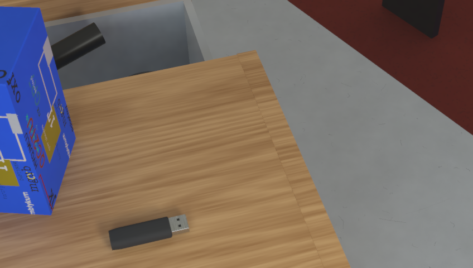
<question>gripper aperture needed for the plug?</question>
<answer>About 14 millimeters</answer>
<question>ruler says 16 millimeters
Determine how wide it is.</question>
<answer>16 millimeters</answer>
